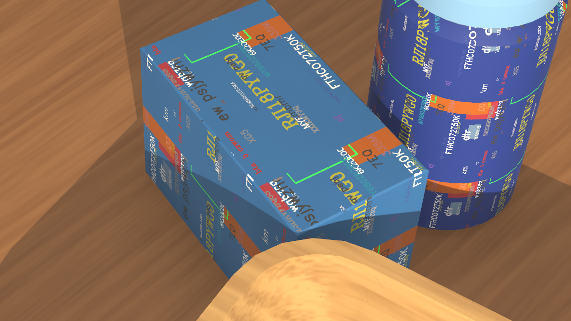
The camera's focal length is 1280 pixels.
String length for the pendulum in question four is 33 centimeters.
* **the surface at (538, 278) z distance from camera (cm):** 59
